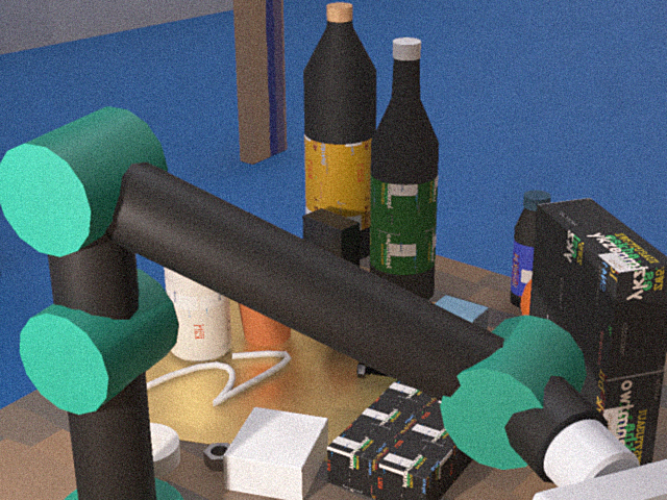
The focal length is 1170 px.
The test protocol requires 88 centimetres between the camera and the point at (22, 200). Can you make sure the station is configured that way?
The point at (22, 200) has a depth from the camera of 81 centimetres.
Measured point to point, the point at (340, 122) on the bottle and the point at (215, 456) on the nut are 48 centimetres apart.
